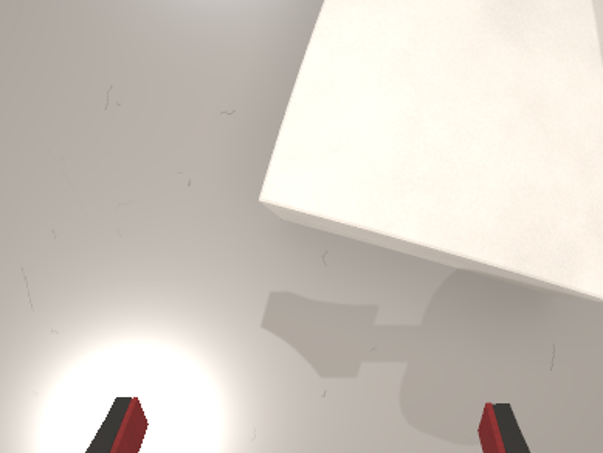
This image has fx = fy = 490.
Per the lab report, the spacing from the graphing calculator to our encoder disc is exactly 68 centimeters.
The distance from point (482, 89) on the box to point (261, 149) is 9.3 centimeters.
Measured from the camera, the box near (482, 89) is 13.8 centimeters away.
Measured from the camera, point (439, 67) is 14 centimeters away.
